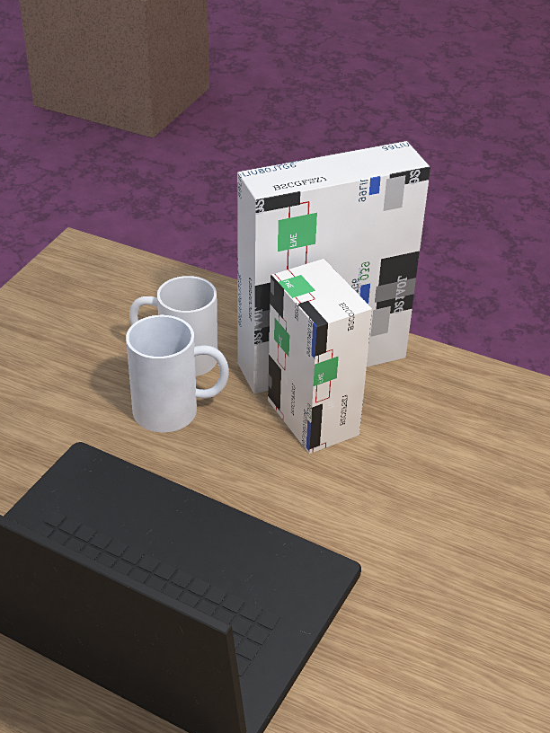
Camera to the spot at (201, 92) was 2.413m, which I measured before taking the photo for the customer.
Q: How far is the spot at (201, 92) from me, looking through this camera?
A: 2.413m.
